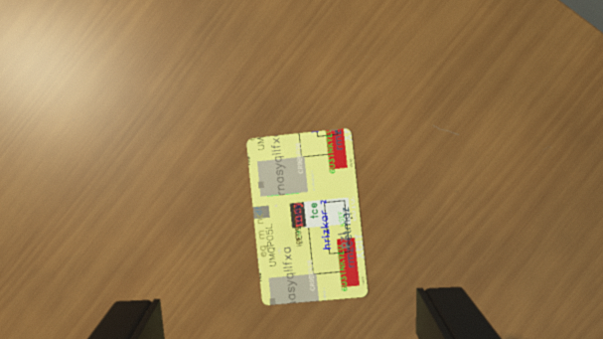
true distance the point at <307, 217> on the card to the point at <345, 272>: 0.034m.
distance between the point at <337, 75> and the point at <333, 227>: 0.078m.
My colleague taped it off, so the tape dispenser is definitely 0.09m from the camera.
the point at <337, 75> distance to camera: 0.238m.
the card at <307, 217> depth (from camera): 0.237m.
